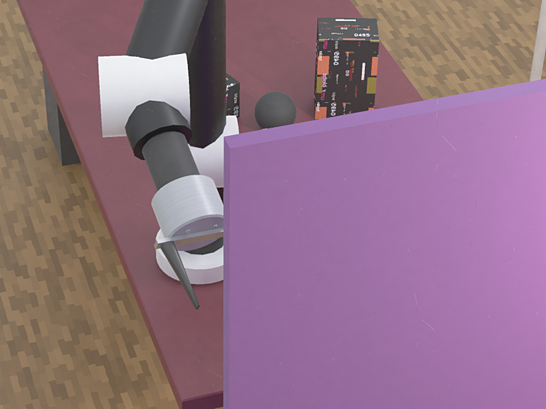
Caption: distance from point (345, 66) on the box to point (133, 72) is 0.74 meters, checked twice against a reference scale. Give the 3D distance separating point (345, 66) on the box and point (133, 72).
0.74 meters

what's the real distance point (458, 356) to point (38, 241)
2.13 meters

